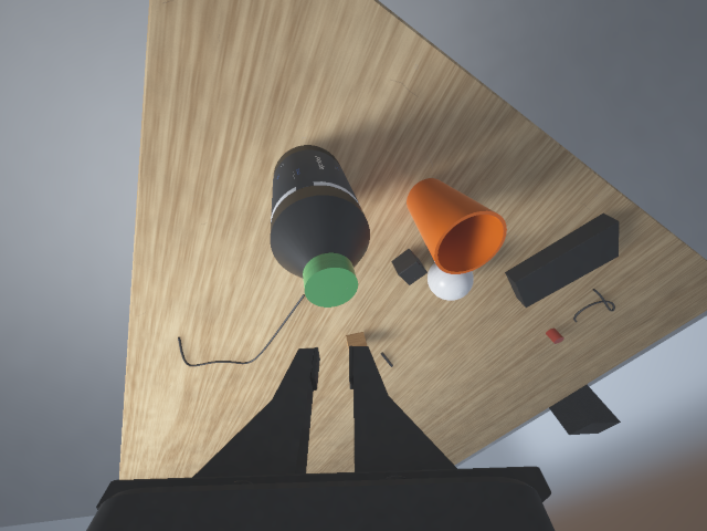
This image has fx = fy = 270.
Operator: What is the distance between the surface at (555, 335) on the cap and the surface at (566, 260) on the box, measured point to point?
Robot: roughly 24.4 cm
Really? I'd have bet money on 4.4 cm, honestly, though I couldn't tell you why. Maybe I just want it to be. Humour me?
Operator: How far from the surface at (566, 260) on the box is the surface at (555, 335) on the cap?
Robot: roughly 24.4 cm
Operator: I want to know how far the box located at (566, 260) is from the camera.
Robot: roughly 38.8 cm
